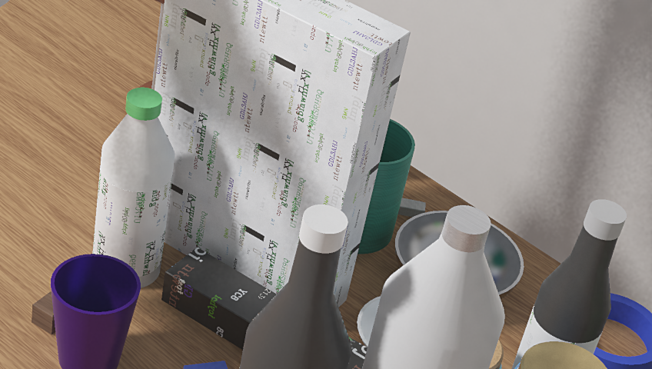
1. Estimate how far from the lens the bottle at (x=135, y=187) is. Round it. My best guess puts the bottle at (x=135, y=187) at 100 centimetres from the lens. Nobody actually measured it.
roughly 122 centimetres
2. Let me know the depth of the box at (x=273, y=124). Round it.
roughly 120 centimetres
